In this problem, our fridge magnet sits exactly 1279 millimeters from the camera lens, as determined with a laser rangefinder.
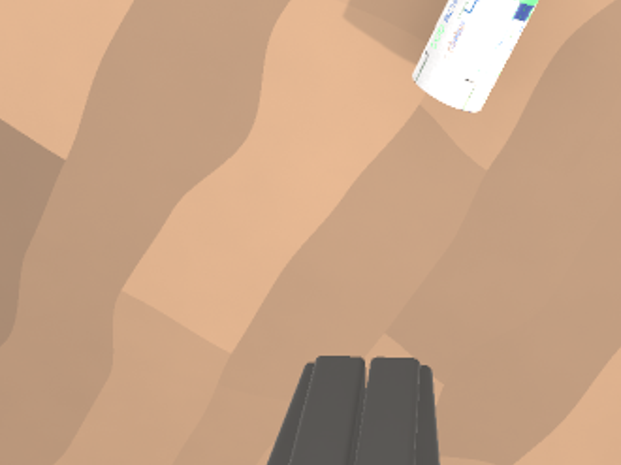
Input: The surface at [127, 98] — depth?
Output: 302 millimeters.
